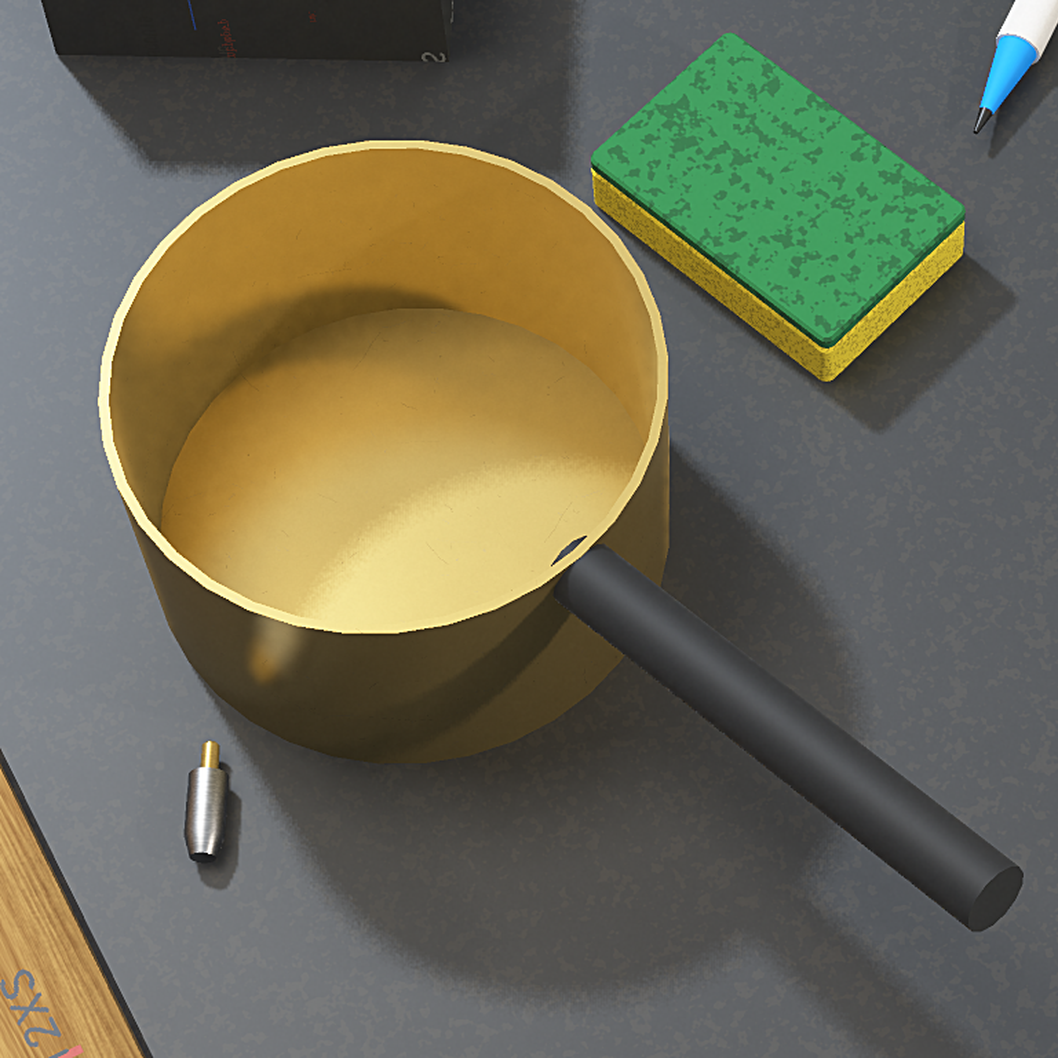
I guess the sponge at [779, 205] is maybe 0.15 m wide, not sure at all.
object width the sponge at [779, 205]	0.07 m
